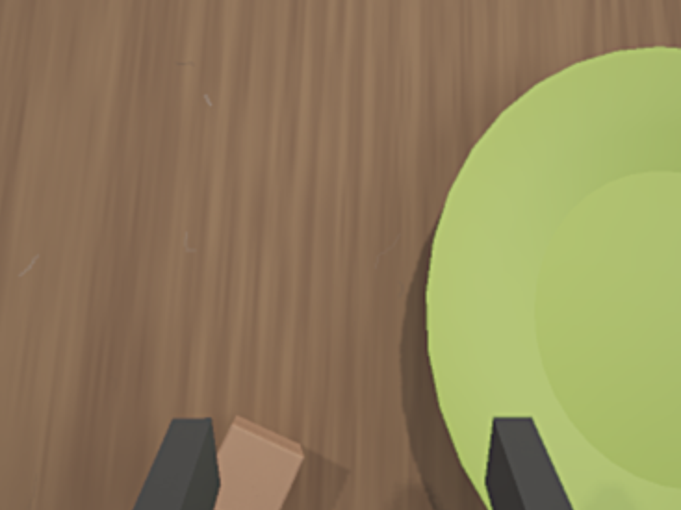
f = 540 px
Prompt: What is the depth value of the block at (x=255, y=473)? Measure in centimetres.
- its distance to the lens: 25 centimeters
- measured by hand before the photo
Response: 25 centimeters

